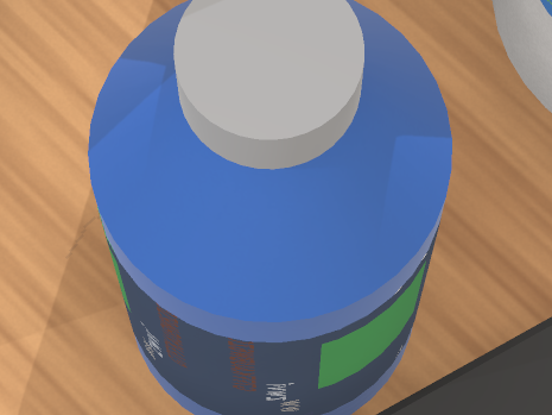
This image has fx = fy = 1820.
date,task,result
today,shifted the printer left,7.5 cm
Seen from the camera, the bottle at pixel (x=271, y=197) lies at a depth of 29.9 cm.
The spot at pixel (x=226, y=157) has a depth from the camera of 29.3 cm.
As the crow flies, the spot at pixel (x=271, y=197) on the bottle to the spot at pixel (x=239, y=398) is 8.3 cm.
